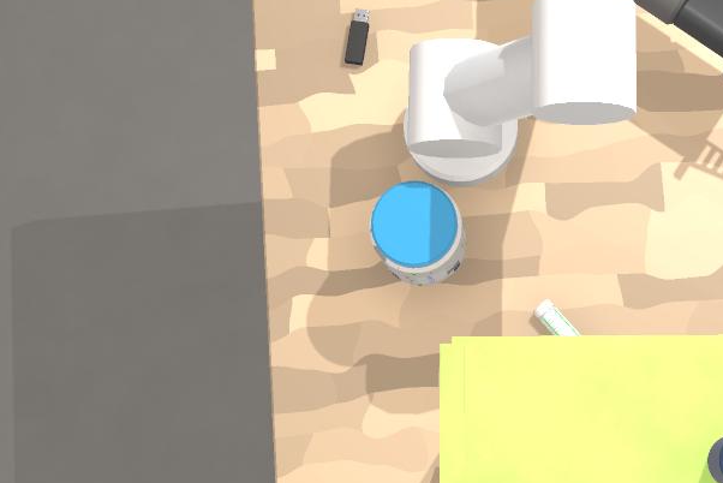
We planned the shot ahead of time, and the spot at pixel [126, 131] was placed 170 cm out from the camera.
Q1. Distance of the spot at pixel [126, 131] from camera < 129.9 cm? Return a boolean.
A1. False

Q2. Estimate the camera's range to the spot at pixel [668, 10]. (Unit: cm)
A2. Around 102.7 cm

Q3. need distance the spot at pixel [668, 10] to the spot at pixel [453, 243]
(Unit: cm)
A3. Around 21 cm

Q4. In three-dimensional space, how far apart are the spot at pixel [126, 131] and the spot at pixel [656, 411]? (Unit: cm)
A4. Around 111.6 cm

